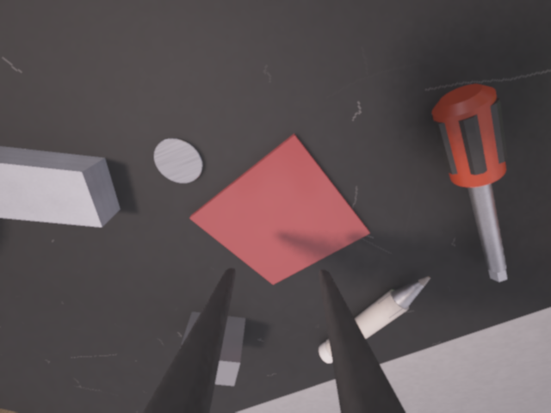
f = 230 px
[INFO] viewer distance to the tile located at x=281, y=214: 12.3 cm
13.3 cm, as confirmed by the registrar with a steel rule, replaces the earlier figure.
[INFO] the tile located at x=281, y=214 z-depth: 13.3 cm
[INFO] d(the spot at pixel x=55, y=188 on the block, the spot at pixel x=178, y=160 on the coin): 5.7 cm
